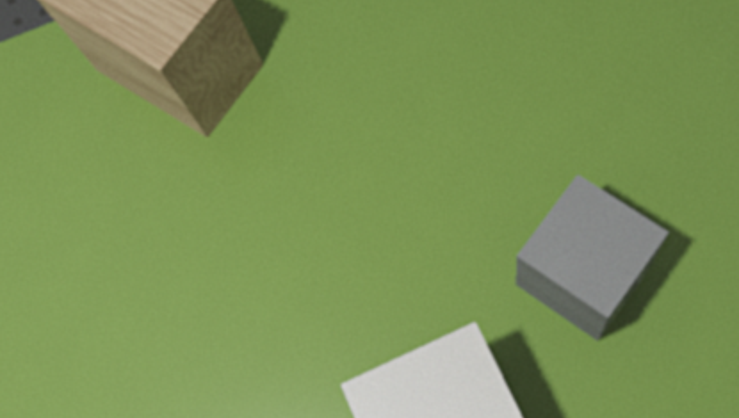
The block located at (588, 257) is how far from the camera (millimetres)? About 374 mm
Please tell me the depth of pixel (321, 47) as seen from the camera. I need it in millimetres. About 472 mm
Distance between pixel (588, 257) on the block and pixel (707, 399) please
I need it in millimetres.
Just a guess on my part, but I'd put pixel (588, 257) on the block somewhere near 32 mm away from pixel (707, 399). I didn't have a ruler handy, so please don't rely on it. About 82 mm
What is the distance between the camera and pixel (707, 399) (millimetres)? About 390 mm
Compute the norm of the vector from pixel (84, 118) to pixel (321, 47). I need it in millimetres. About 121 mm
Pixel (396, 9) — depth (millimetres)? About 474 mm
